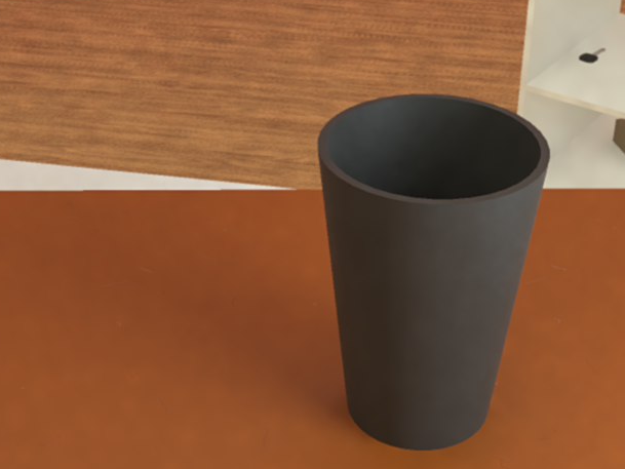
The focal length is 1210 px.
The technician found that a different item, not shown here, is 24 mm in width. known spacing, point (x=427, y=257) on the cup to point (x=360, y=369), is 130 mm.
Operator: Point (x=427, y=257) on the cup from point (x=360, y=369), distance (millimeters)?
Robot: 130 mm
